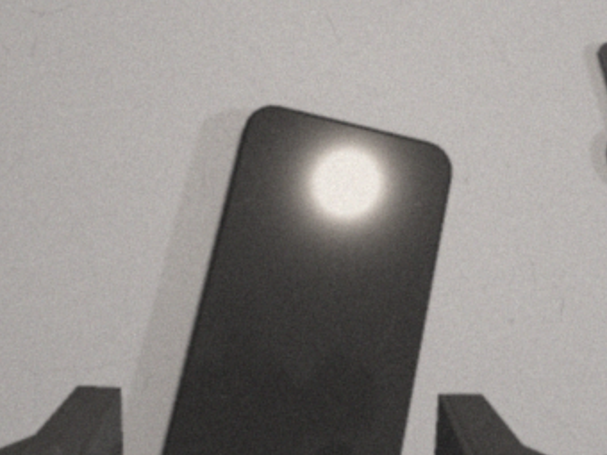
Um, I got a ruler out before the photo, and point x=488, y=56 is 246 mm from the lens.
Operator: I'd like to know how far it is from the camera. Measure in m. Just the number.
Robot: 0.246
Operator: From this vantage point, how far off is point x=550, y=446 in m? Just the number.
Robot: 0.231
